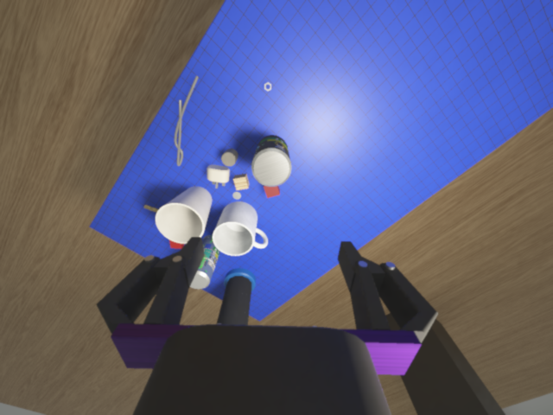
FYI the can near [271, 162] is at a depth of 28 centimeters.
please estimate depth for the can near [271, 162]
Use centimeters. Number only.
28
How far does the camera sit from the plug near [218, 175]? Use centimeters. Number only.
36.3
